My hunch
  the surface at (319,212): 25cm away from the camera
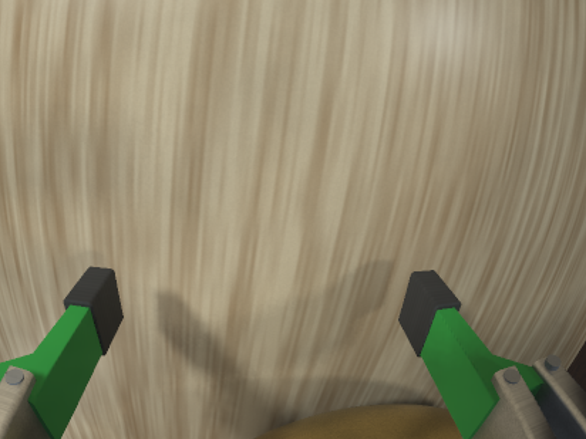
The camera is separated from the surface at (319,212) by 11.9cm.
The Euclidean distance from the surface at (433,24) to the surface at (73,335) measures 14cm.
